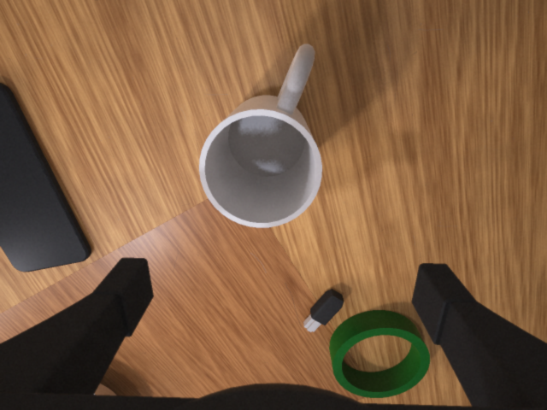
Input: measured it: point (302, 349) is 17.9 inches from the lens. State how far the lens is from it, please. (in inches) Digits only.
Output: 17.9
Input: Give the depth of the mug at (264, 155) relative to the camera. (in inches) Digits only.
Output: 13.5
